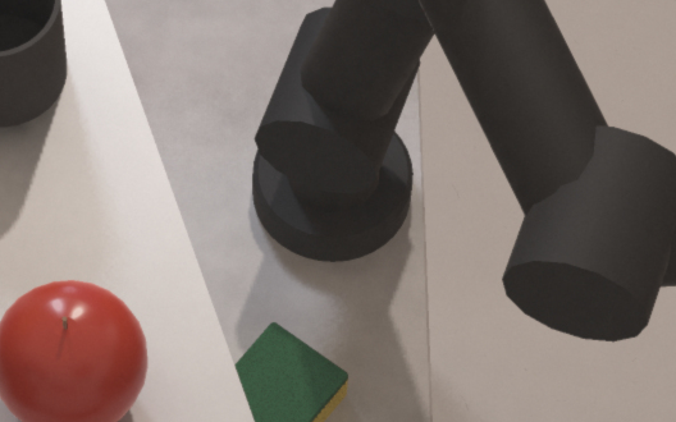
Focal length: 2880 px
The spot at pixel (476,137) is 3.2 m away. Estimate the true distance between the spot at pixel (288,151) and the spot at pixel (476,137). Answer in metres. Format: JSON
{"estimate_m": 1.2}
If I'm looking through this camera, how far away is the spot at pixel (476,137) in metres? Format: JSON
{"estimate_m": 3.2}
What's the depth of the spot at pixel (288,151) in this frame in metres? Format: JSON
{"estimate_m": 2}
